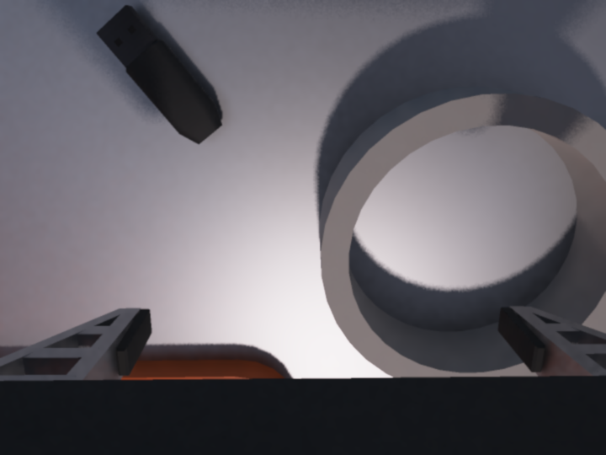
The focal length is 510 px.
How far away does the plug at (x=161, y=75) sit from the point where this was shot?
Around 14.4 cm.
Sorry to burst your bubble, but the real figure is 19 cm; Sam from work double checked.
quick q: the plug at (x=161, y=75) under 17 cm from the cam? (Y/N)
N
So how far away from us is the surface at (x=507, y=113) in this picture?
17.2 cm from the camera.
